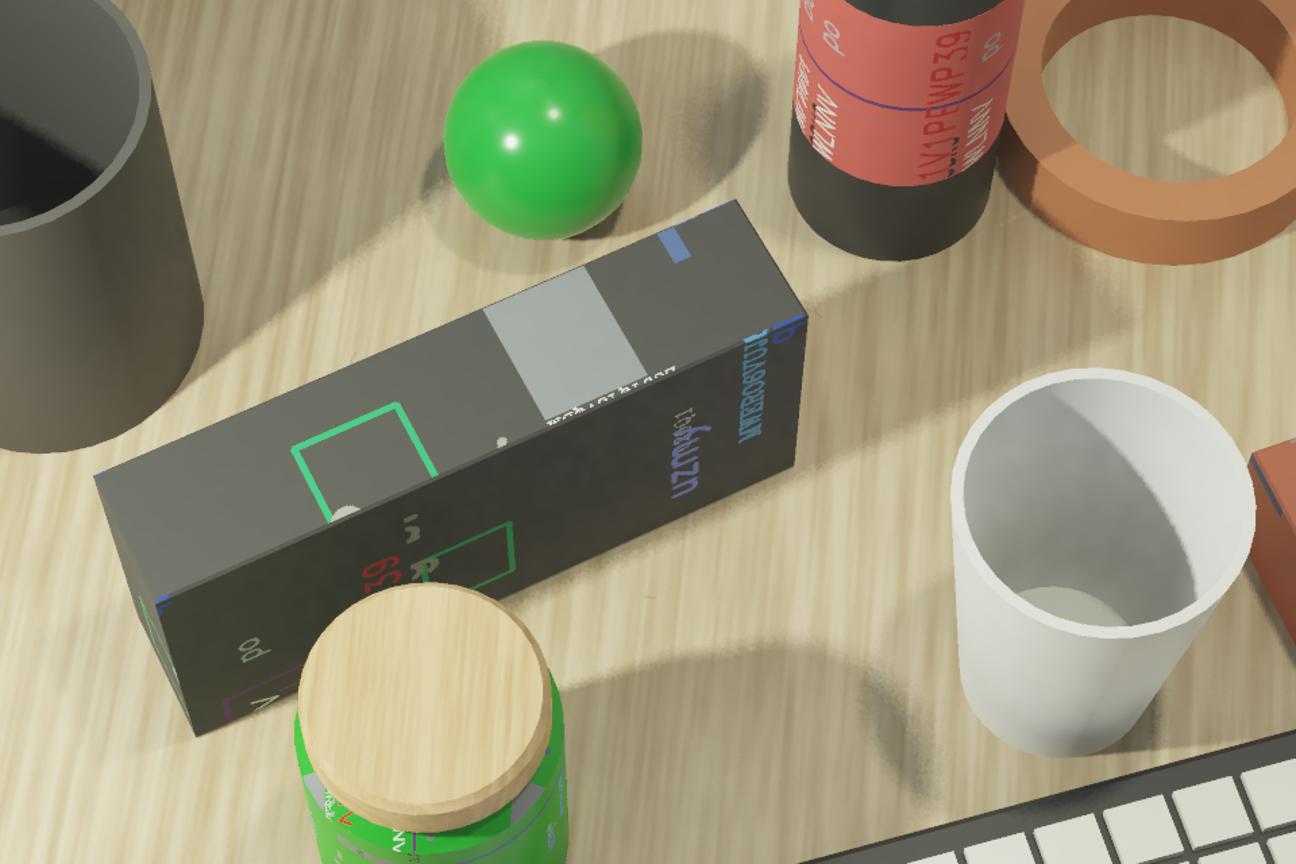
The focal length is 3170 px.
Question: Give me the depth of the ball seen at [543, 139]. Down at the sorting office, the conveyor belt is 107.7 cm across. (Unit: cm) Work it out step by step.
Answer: True size ≈ 5.5 cm
Endpoints: (444, 140), (641, 140)
Size in the image = 641 − 444 = 197 px
Distance from the camera = focal length × true size / size in the image = 3170 × 5.5 / 197 = 88.5 cm
